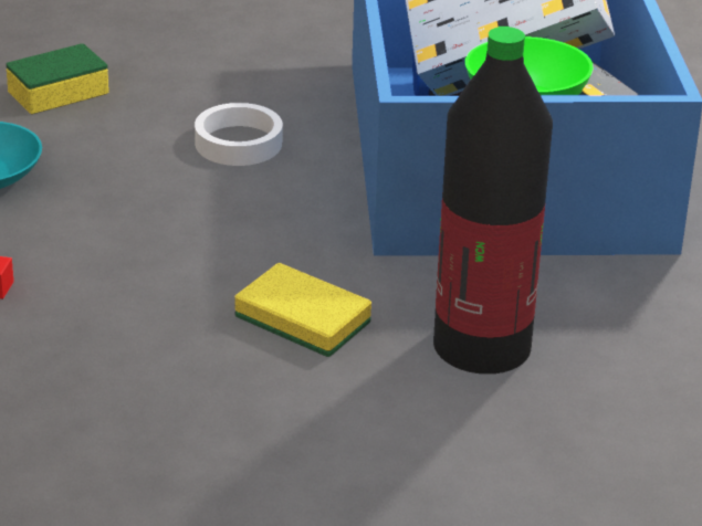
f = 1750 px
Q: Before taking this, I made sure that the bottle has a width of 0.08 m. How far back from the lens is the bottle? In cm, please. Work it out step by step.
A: True size = 8.0 cm, as given
Edges: (443, 197), (544, 203)
Apparent size = sqrt((544 - 443)^2 + (203 - 197)^2) = 101 px
Depth = focal length * true size / apparent size = 1750 * 8.0 / 101 = 138.6 cm
